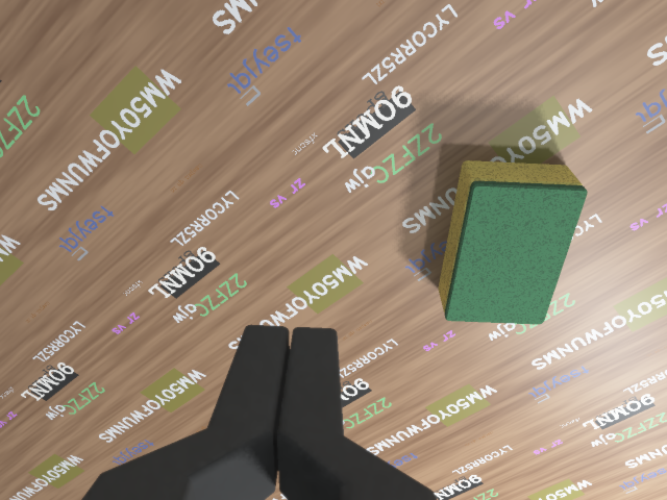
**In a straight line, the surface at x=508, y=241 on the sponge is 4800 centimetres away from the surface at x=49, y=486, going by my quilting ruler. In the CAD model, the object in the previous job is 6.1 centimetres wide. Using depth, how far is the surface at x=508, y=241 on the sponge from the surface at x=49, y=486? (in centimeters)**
That 4800 centimetres doesn't fit this picture. I'd estimate 48.8 centimetres.

